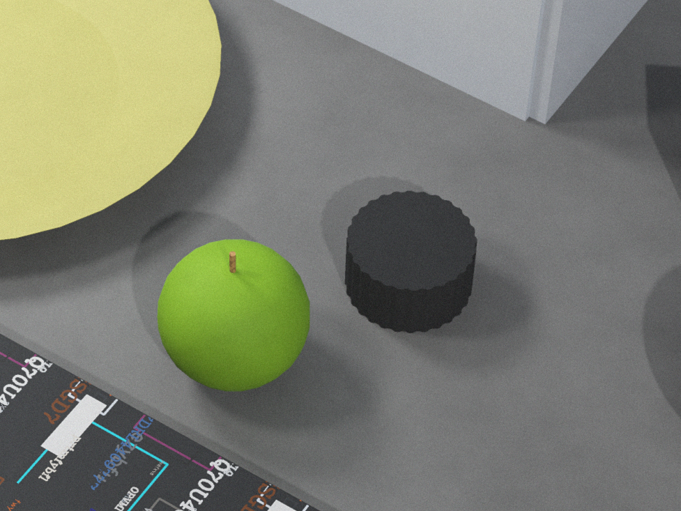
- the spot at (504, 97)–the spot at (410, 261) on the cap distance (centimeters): 12
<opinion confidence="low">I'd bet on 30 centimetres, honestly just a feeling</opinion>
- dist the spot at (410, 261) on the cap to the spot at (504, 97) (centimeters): 12
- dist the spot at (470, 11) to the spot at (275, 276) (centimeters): 17
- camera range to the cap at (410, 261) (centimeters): 83
